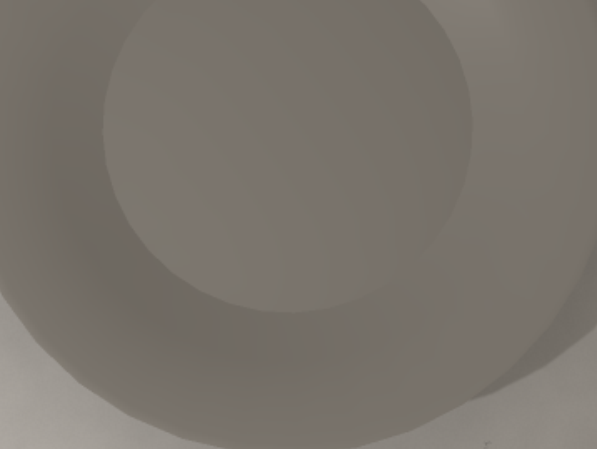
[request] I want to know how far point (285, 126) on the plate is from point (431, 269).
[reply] roughly 2.6 inches
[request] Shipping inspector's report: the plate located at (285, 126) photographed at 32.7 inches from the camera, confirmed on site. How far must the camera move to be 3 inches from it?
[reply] 29.7 inches
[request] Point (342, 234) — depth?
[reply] roughly 32.6 inches
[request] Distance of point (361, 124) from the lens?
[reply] roughly 32.7 inches
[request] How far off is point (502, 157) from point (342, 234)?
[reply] roughly 2.2 inches
